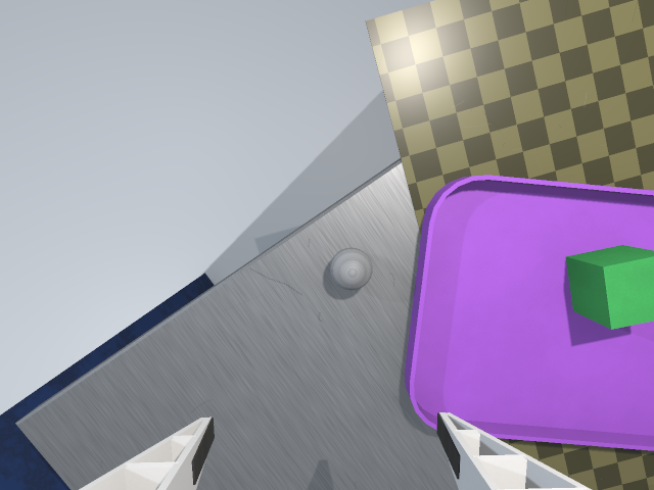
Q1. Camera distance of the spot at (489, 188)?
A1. 27.6cm

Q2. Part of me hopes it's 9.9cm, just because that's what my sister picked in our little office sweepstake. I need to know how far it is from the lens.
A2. 27.6cm

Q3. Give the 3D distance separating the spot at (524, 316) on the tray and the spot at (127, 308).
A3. 117.4cm

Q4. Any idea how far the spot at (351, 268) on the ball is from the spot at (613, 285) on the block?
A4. 15.2cm

